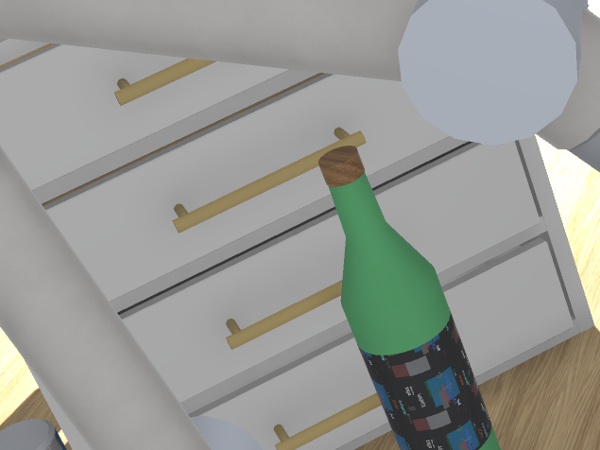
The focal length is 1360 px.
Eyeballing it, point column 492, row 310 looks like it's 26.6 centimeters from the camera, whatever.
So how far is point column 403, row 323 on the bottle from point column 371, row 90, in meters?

0.192 metres.

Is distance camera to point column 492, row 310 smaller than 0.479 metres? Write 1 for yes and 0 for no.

0

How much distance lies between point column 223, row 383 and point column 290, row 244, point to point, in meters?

0.134 metres.

